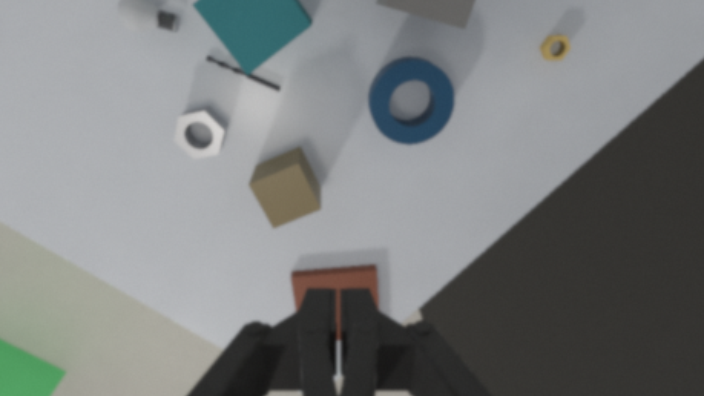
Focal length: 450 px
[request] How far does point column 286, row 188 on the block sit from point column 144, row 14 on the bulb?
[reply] around 14.1 cm
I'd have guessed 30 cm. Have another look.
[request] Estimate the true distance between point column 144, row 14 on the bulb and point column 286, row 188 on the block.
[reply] around 14.1 cm
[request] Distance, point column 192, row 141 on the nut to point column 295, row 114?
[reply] around 7.8 cm
